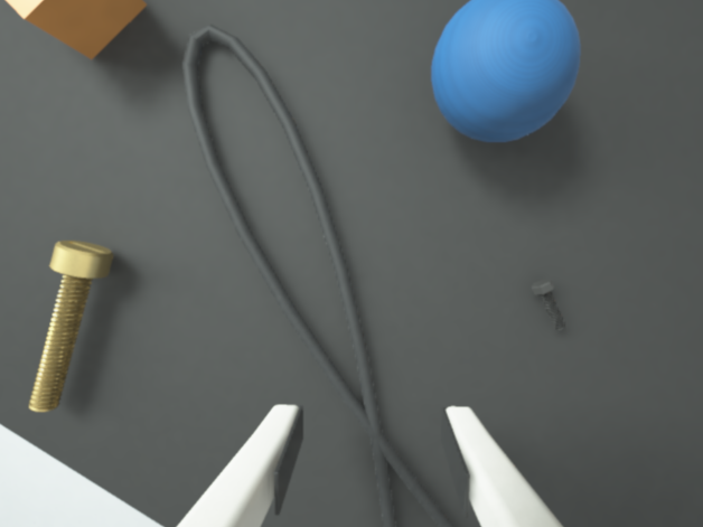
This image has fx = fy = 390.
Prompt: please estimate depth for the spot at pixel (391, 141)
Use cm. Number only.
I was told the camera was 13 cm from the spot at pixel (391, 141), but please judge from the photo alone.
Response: 16.1

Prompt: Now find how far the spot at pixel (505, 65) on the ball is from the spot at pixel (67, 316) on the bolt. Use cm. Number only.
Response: 18.3

